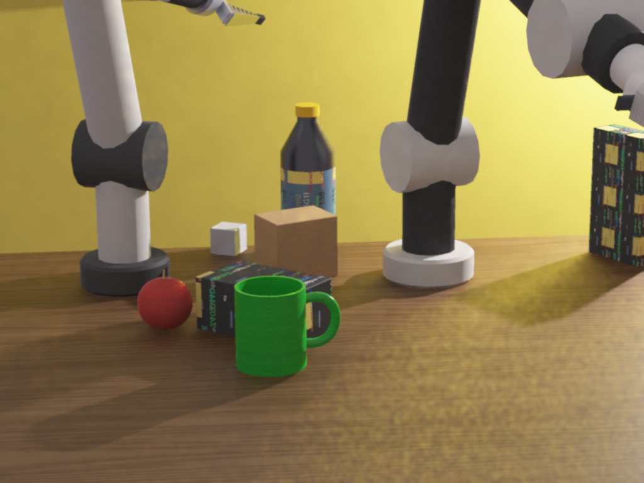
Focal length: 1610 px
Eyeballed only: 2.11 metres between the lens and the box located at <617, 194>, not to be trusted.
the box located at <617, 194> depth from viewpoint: 1.99 metres
